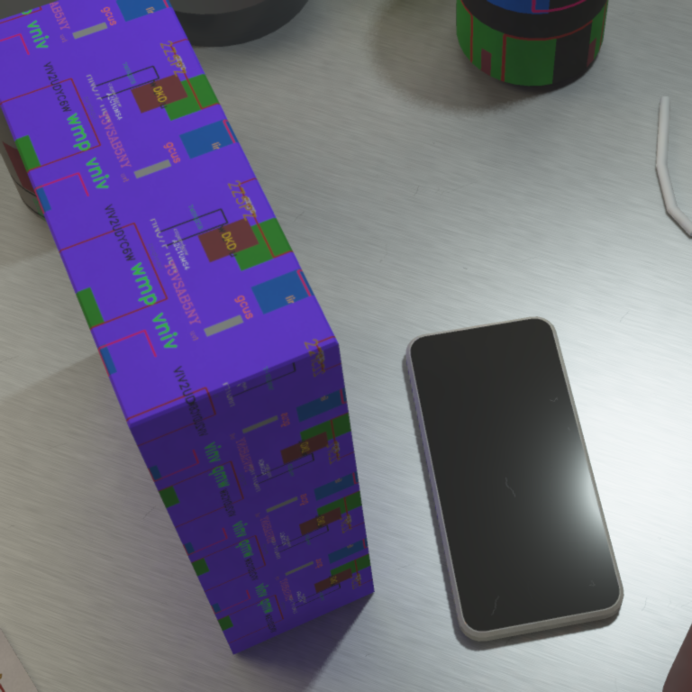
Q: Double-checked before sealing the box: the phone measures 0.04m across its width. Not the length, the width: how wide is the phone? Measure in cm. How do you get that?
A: Actual span = 4.0 cm (your figure)
There's nothing to calculate: the width is 4.0 cm.
